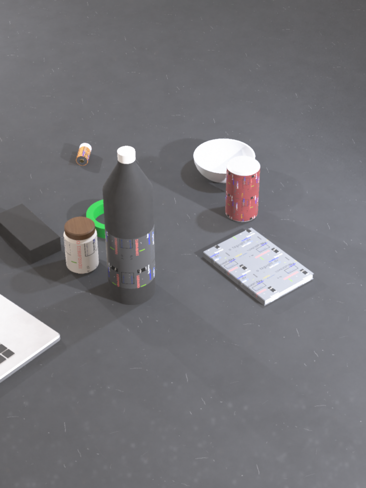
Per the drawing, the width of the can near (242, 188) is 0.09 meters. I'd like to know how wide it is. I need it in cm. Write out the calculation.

Real size ≈ 9.0 cm, as given
Answer: 9.0 cm
